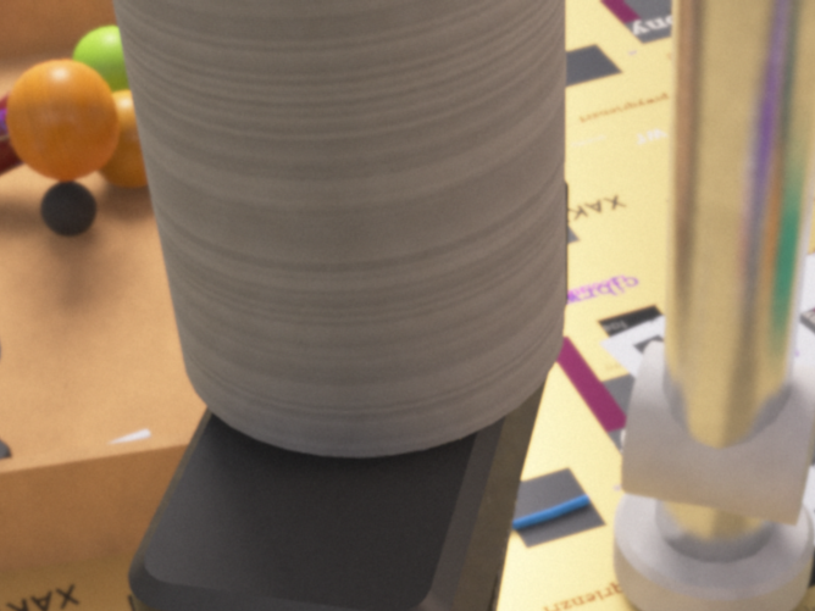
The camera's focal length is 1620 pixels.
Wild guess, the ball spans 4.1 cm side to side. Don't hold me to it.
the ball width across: 3.9 cm
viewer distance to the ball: 111.9 cm
